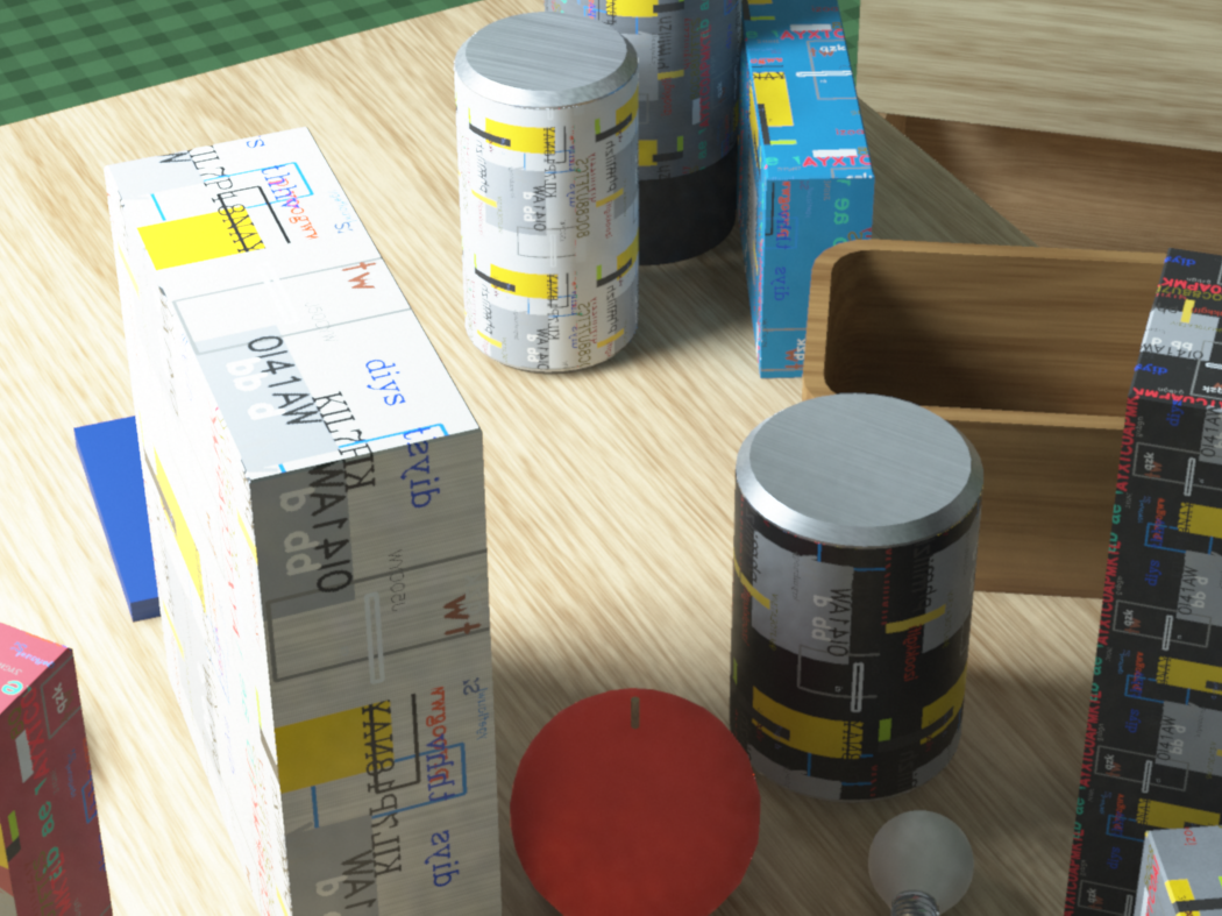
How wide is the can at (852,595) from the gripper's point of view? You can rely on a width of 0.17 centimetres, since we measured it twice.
I think there's been a mix-up: it looks like 7.3 centimetres, not 0.17 centimetres.
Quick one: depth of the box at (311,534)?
74.6 centimetres.
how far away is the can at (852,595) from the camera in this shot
86.3 centimetres.
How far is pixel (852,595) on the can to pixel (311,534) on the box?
19.1 centimetres.
